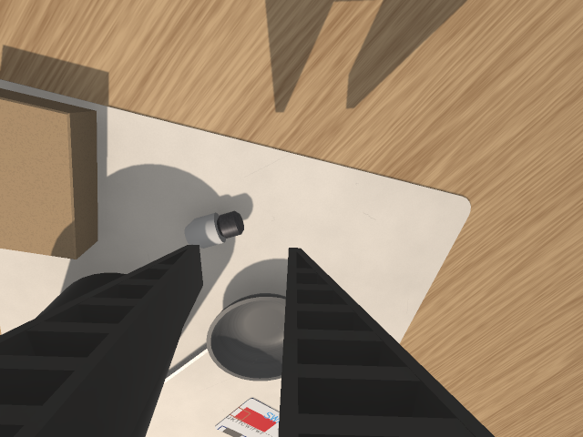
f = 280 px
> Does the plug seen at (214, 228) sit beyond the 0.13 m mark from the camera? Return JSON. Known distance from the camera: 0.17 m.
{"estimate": true}
